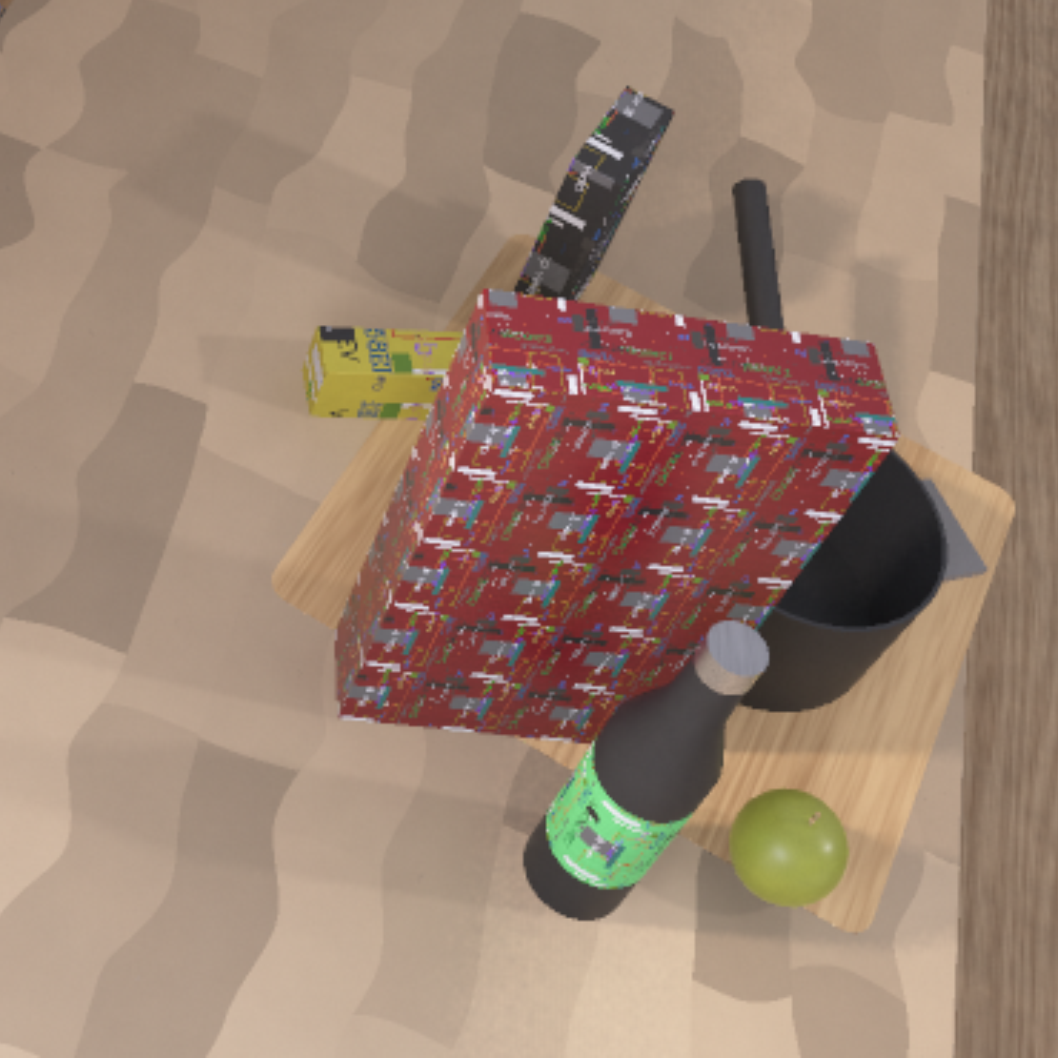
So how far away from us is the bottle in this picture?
Roughly 0.938 meters.
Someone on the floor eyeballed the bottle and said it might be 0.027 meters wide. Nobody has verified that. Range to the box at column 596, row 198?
I'd estimate 1.203 meters.
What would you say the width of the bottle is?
The bottle: about 0.057 meters.
